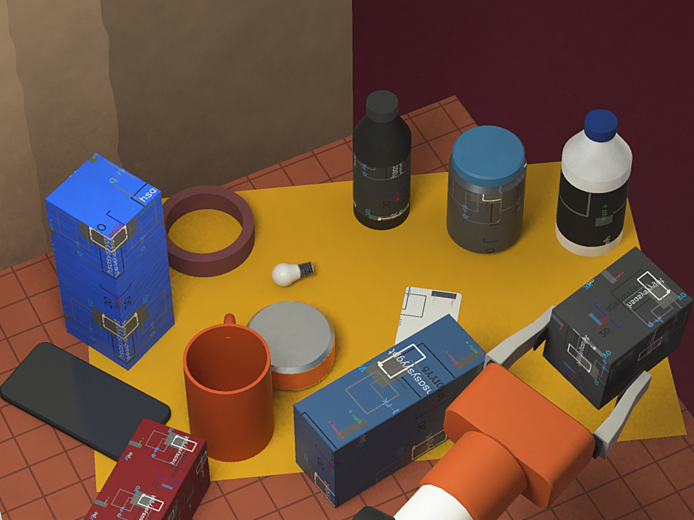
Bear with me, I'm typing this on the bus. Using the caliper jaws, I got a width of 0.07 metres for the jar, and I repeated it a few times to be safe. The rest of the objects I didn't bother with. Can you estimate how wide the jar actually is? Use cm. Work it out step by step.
True size = 7.0 cm (your figure)
No estimate is needed, so the answer is 7.0 cm.
